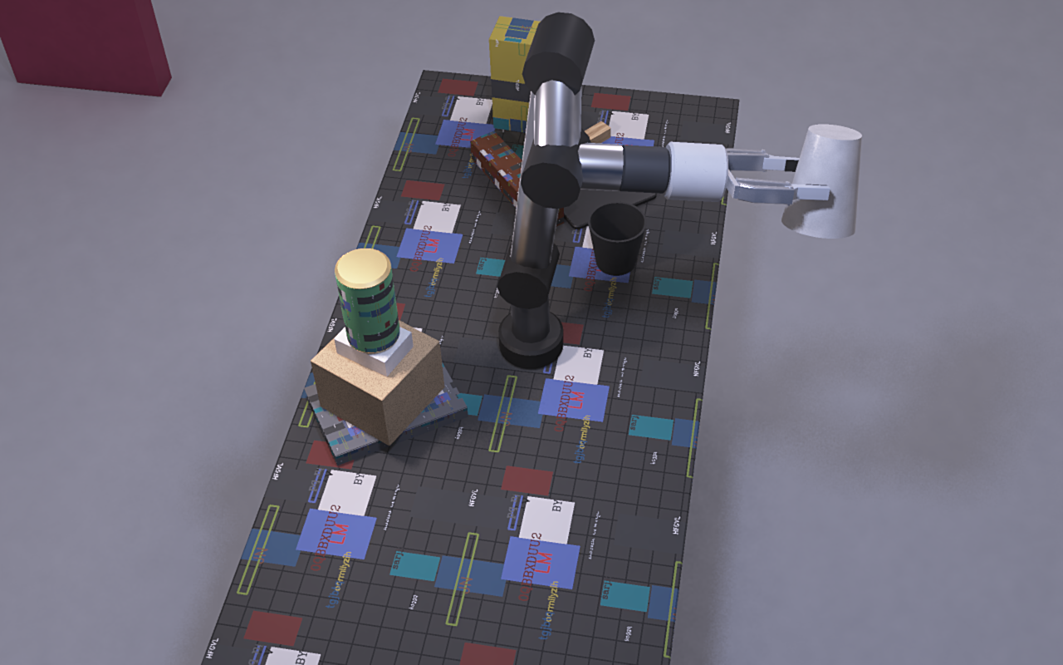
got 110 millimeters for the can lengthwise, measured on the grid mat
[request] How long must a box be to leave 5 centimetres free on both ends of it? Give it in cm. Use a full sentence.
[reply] Going by the figure you gave, it's 21 centimetres.
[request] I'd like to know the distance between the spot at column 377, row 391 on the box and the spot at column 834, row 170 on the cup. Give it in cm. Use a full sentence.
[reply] As the crow flies, the spot at column 377, row 391 on the box to the spot at column 834, row 170 on the cup is 50 centimetres.
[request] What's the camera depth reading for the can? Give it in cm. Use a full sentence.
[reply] The z-distance from the camera to the can is 134 centimetres.
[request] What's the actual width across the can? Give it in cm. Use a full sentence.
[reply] The physical width of the can comes out to 5 centimetres.
